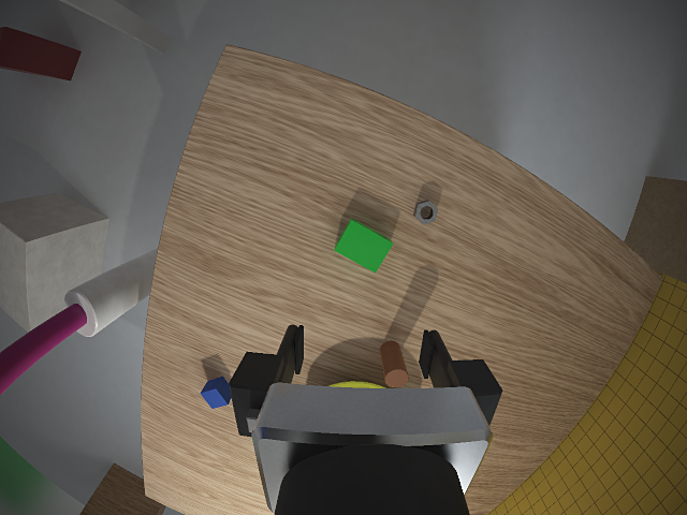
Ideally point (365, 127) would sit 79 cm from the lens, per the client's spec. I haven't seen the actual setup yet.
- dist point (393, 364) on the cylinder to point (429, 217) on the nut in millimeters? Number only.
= 185
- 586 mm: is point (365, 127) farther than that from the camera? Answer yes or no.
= no
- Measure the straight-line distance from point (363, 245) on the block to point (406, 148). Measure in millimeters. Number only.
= 128
